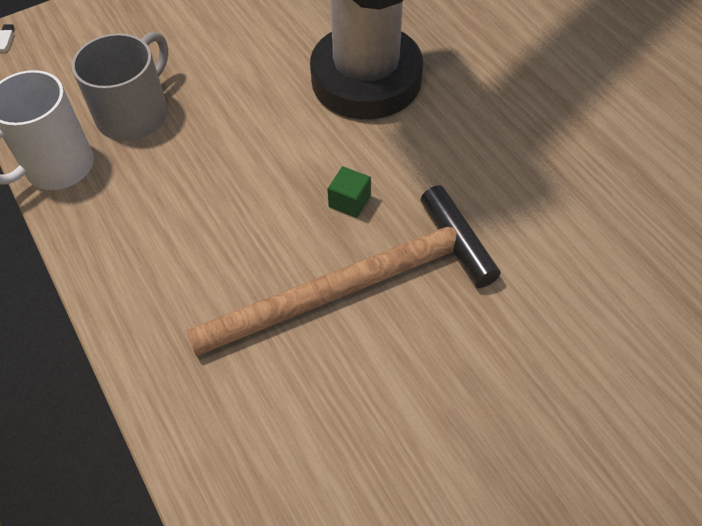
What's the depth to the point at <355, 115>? Approximately 823 mm.
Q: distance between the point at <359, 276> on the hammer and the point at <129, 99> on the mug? I get 307 mm.
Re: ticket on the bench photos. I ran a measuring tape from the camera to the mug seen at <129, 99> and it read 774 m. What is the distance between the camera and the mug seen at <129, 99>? I think there's been a mix-up: it looks like 774 mm, not 774 m.
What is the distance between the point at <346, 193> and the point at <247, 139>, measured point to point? roughly 152 mm
